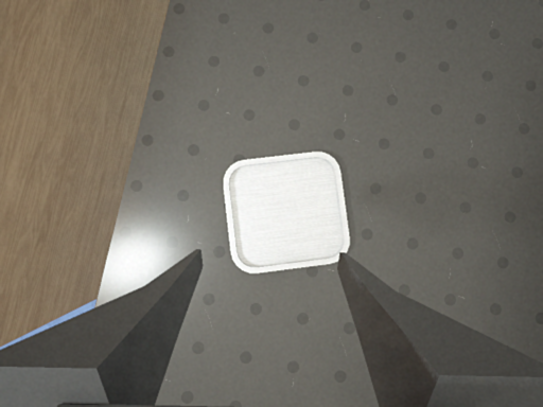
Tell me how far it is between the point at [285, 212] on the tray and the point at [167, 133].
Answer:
0.174 metres
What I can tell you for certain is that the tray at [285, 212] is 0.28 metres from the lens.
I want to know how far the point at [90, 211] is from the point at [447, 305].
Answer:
0.833 metres
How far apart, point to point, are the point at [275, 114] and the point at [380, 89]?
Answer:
0.139 metres
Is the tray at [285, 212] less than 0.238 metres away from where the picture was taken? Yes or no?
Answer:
no
